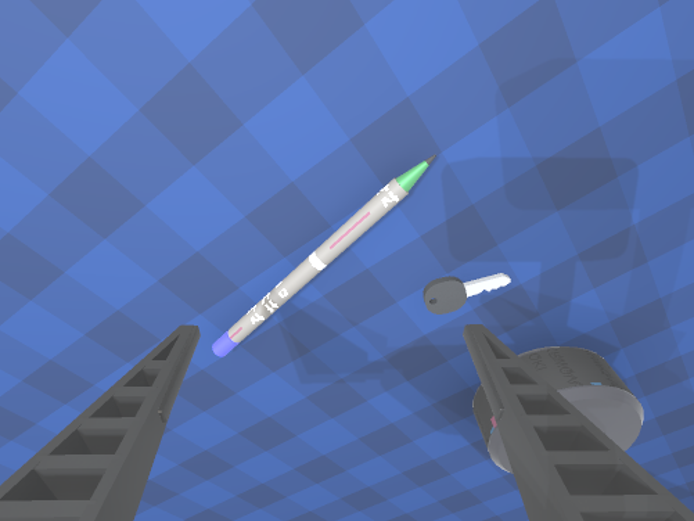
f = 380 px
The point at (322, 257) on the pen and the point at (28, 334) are 161 mm apart.
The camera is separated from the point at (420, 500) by 322 mm.
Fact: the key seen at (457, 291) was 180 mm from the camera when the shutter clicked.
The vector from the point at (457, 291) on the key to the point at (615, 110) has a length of 93 mm.
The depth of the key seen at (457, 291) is 180 mm.
